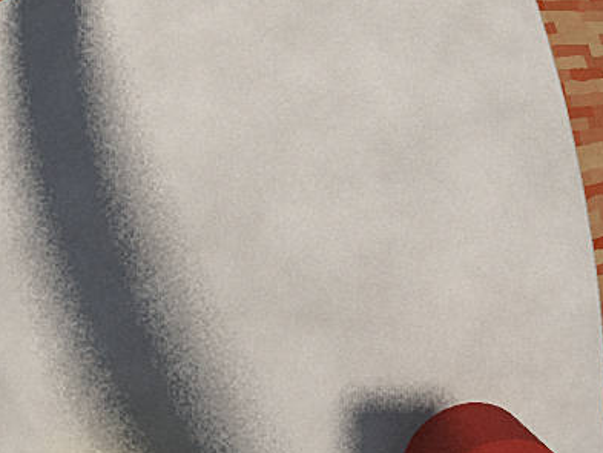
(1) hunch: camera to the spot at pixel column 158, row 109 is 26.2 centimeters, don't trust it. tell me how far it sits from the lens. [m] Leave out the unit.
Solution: 0.19
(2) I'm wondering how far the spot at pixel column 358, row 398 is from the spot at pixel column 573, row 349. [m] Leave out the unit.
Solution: 0.092
